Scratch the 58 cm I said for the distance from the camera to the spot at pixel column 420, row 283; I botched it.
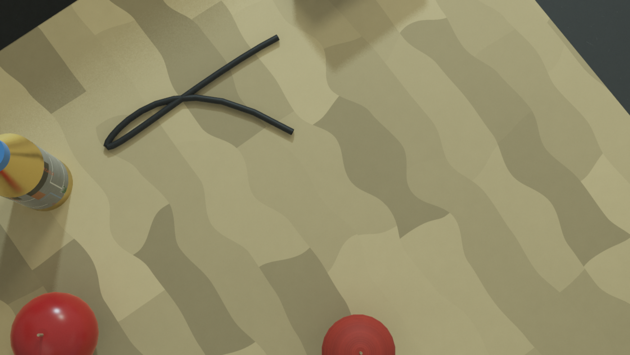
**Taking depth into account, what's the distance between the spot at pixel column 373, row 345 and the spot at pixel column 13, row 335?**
~32.9 cm

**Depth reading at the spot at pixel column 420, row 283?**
~78.3 cm

